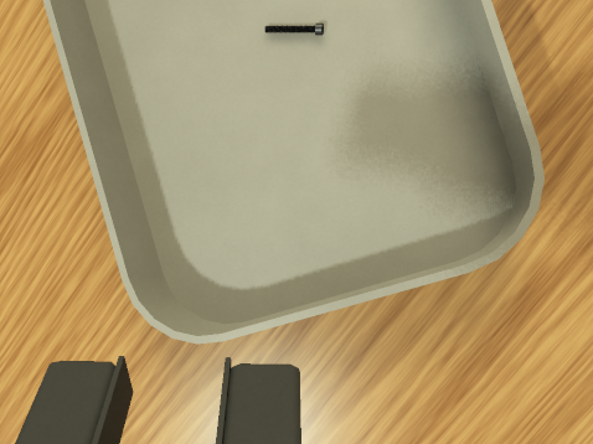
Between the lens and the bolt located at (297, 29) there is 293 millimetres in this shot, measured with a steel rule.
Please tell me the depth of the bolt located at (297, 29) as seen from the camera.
293 millimetres.
